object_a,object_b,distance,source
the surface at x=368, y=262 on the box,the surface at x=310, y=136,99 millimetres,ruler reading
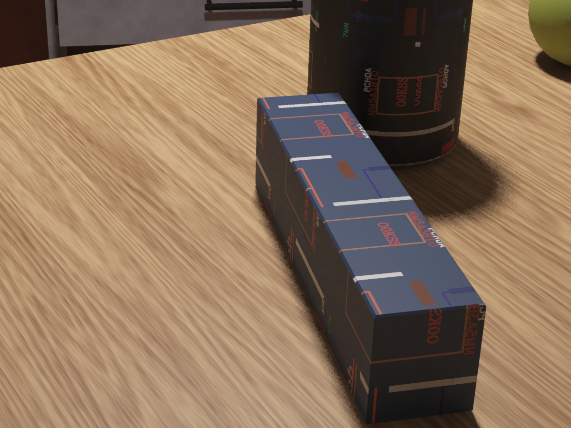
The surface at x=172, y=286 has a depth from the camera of 457 millimetres.
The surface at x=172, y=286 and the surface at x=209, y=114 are 164 millimetres apart.
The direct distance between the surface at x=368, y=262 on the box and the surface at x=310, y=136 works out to 99 millimetres.
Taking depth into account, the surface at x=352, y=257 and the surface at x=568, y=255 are 130 millimetres apart.
